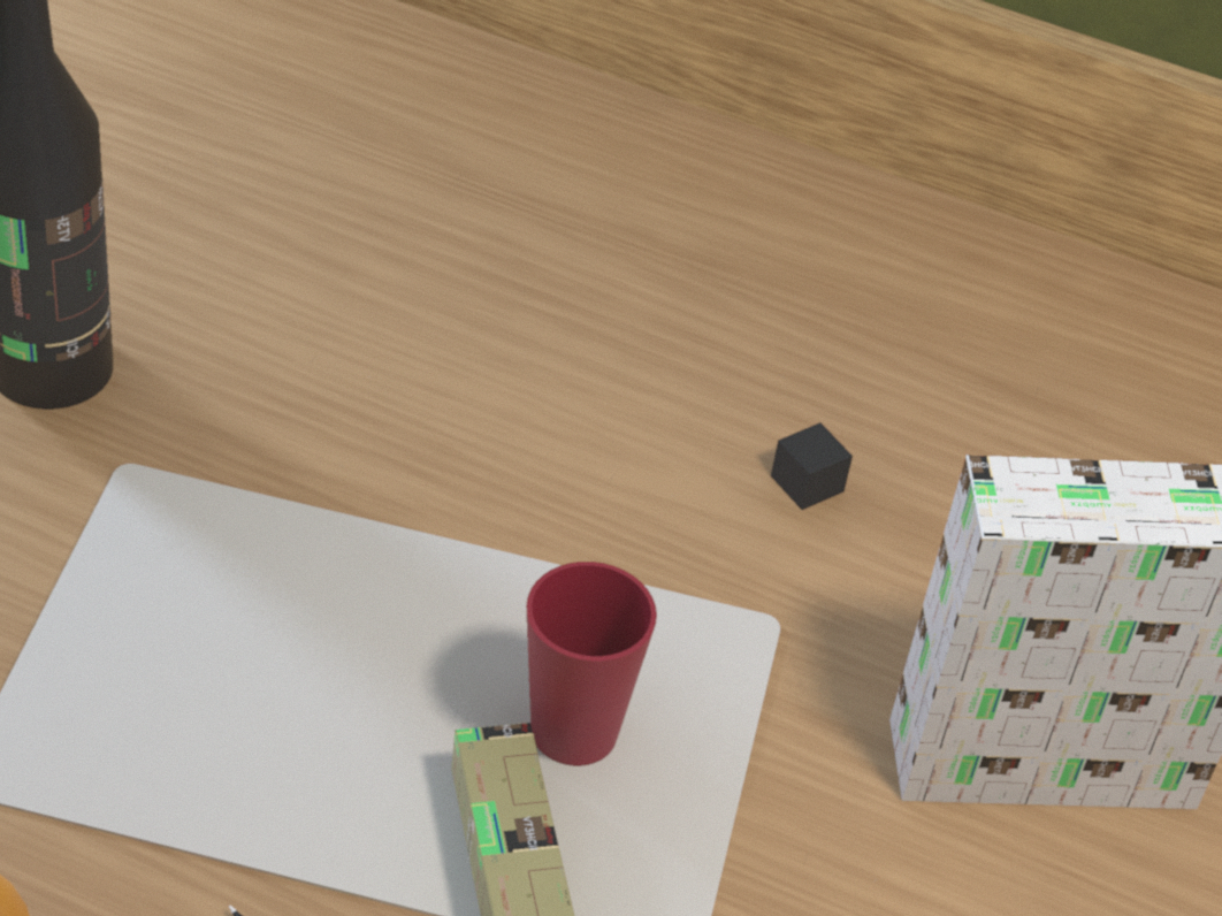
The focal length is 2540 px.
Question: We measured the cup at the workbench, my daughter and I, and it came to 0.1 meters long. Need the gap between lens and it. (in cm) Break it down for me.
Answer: Physical size = 10.0 cm (from the question)
Edge pixels: (591, 562), (591, 763)
Apparent size = 763 - 562 = 201 px
Depth = focal length × physical size / apparent size = 2540 × 10.0 / 201 = 126.4 cm
